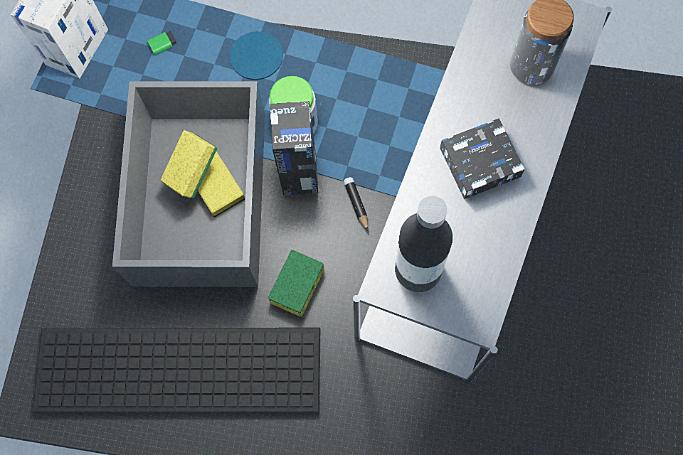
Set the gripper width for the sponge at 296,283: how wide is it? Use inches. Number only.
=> 2.4
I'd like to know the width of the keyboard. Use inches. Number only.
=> 5.1
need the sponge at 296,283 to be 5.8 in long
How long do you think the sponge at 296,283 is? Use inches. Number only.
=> 3.5
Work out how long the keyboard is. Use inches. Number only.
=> 17
